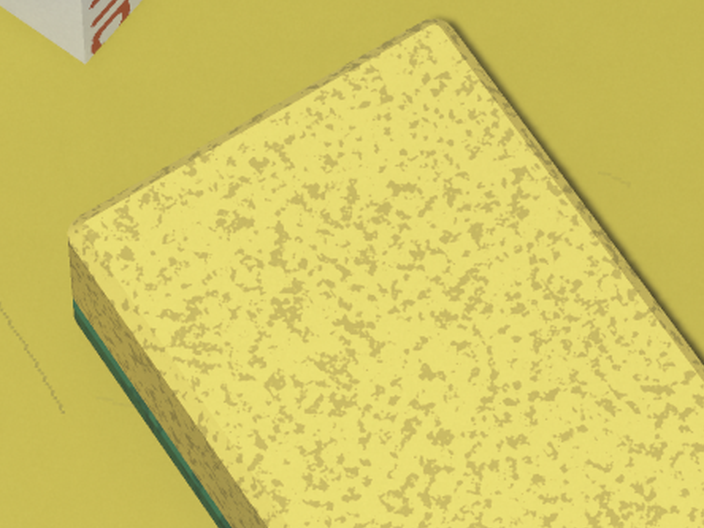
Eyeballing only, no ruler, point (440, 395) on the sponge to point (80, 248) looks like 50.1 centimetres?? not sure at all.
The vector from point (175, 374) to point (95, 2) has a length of 6.4 centimetres.
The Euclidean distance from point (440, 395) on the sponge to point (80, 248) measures 5.2 centimetres.
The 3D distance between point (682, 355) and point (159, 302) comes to 6.9 centimetres.
